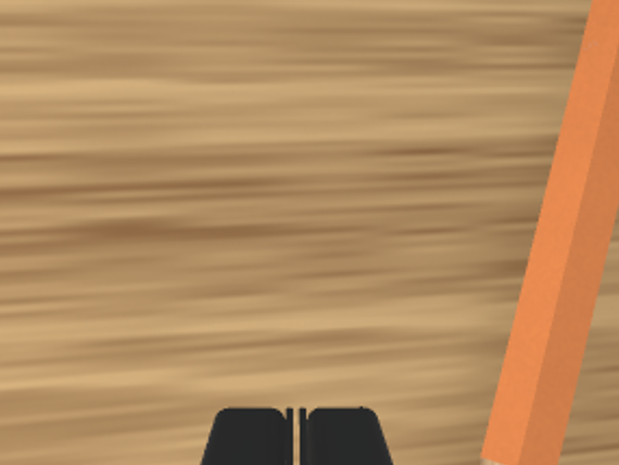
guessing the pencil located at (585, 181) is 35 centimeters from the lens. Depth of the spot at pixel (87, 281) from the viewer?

13.4 centimeters

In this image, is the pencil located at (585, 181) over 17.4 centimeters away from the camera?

no

